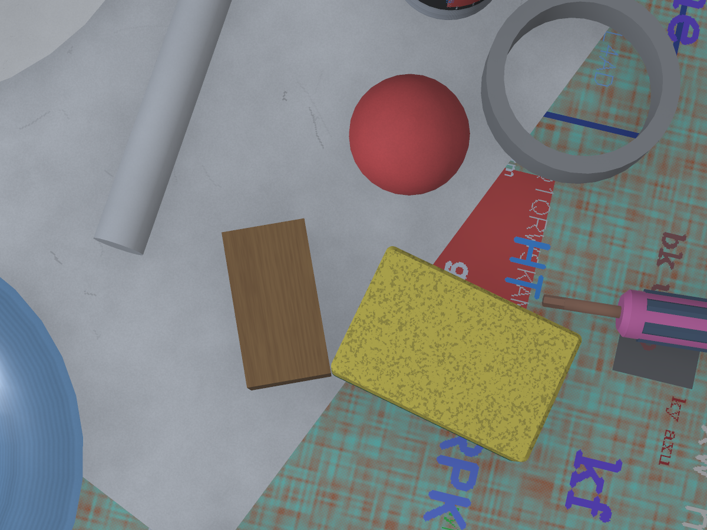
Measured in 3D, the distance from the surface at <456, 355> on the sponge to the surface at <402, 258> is 50 millimeters.
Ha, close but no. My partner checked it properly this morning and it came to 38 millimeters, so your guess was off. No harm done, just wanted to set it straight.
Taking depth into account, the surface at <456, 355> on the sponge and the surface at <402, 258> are 38 millimeters apart.
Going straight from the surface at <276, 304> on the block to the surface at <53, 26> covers 134 millimeters.
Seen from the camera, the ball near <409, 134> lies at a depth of 441 millimeters.
